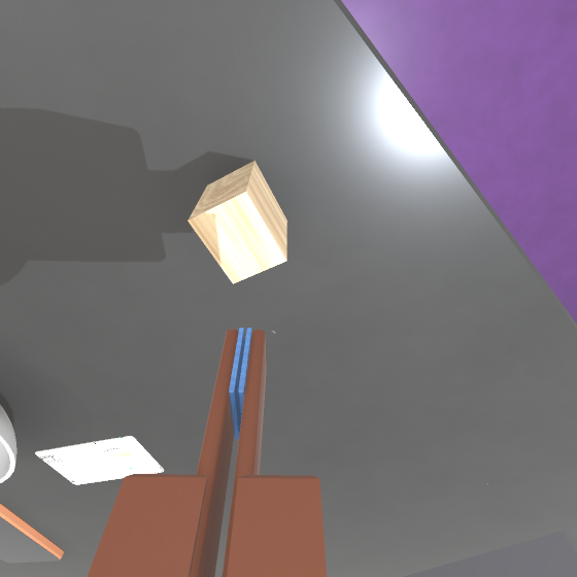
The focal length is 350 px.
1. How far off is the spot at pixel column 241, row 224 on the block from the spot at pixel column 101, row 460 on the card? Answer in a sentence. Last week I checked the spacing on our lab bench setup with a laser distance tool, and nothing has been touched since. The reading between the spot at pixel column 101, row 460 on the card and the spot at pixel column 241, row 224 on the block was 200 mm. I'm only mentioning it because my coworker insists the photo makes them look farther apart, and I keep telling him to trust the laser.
From the spot at pixel column 101, row 460 on the card to the spot at pixel column 241, row 224 on the block it is 200 mm.
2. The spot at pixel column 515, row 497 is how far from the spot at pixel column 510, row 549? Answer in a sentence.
Measured point to point, the spot at pixel column 510, row 549 and the spot at pixel column 515, row 497 are 963 mm apart.
